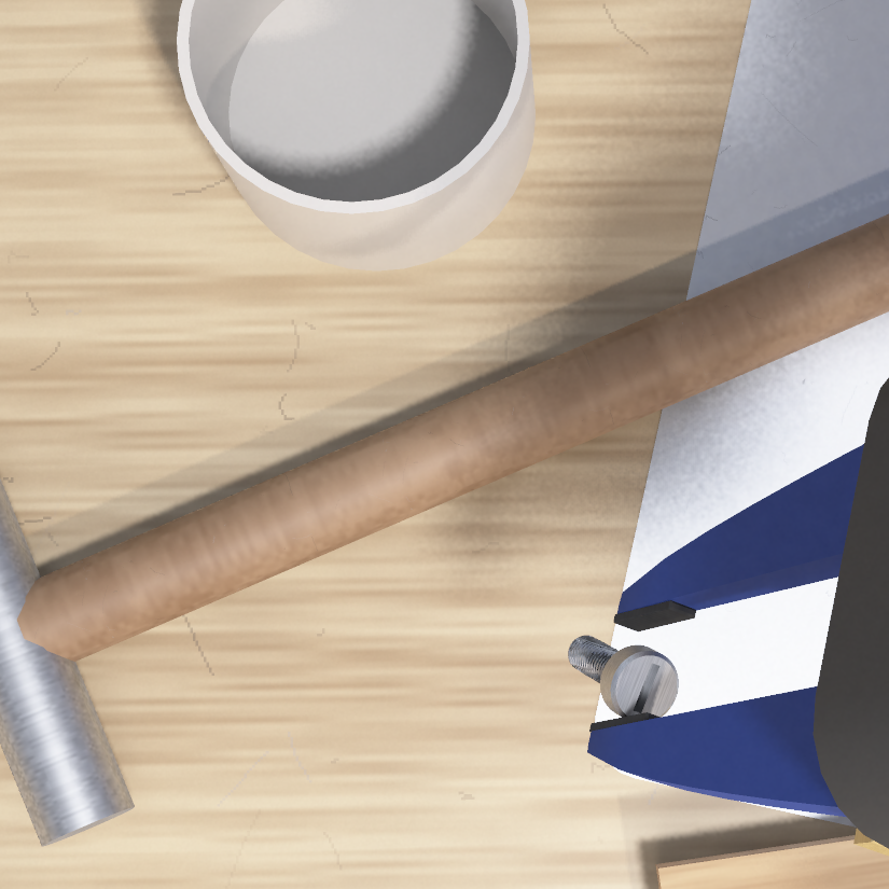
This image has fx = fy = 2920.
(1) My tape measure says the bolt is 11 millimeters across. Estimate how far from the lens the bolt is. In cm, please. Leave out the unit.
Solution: 48.2
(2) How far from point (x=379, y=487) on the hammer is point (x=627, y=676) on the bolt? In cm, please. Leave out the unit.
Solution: 17.1
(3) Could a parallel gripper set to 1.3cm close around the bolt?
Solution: yes
